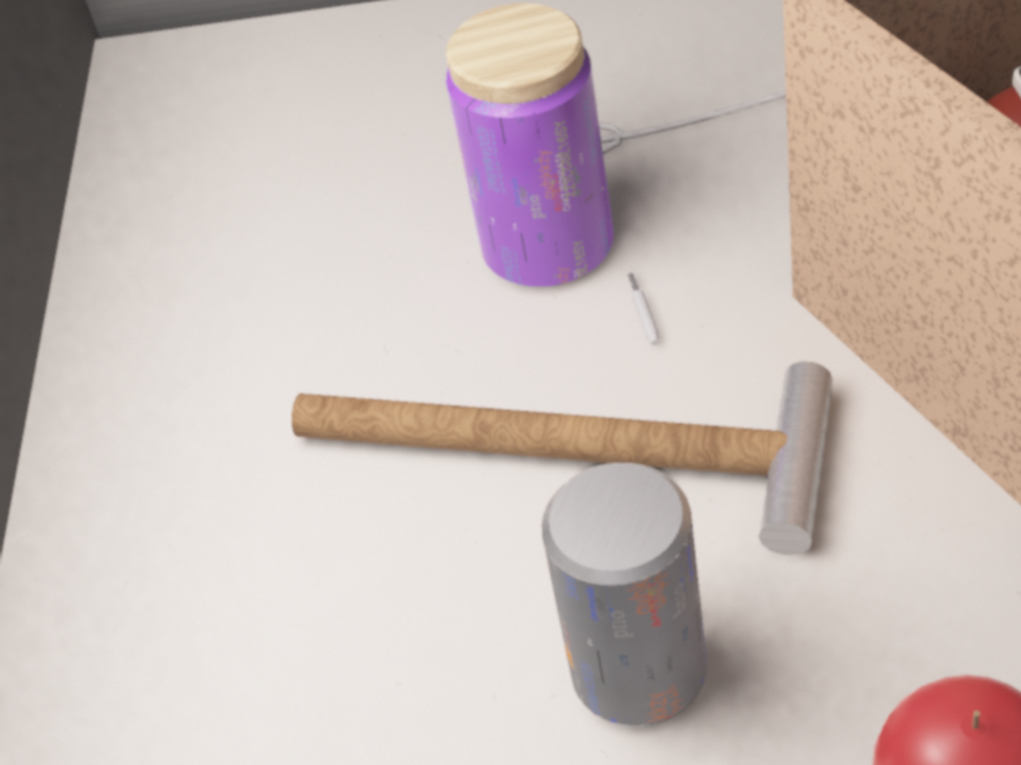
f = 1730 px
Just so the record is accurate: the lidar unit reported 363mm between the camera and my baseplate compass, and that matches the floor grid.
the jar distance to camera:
945mm
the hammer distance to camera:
912mm
